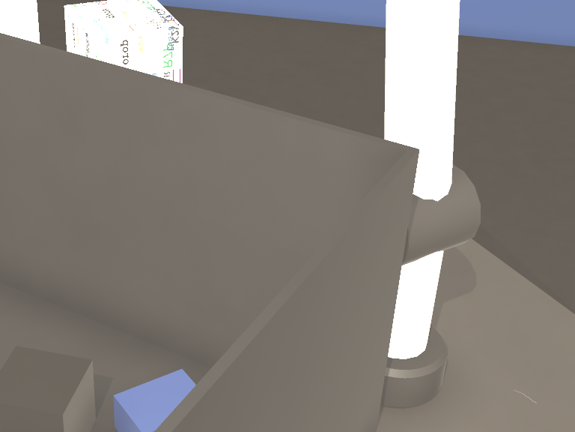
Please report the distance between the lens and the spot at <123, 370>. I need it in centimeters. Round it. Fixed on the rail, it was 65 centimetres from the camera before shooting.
65 centimetres.
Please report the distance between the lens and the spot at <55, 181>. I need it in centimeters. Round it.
65 centimetres.
